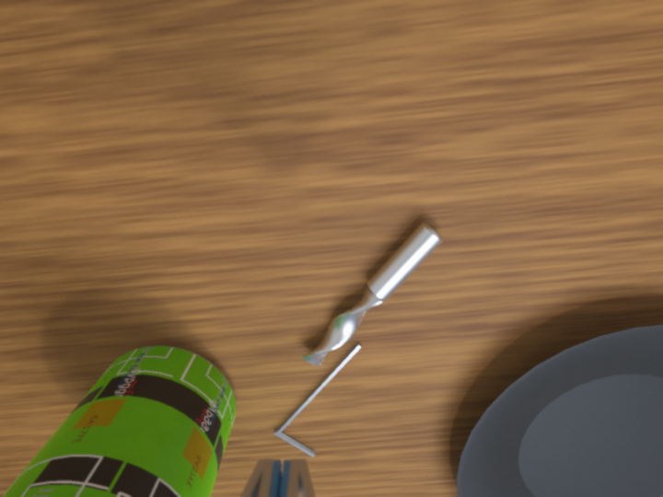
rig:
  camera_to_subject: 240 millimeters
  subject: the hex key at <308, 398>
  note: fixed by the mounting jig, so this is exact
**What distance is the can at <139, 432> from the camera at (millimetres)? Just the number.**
172

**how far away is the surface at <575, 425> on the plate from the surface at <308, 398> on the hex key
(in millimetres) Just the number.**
157

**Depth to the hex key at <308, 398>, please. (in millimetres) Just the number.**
240

